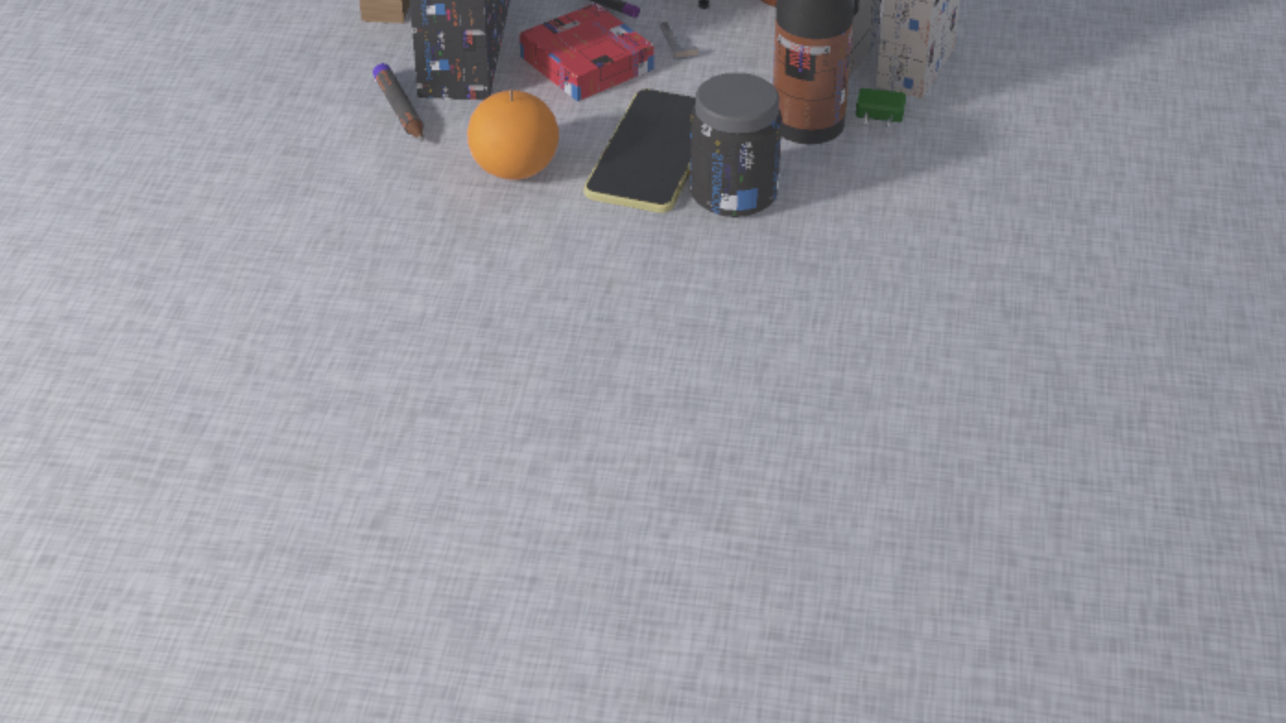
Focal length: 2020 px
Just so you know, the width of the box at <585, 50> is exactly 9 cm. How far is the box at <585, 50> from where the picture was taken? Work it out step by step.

Physical size ≈ 9.0 cm, as given
Edge pixels: (539, 71), (632, 31)
Size in the image = √((632 − 539)² + (71 − 31)²) = 101 px
Distance from the camera = focal length × physical size / size in the image = 2020 × 9.0 / 101 = 180.0 cm
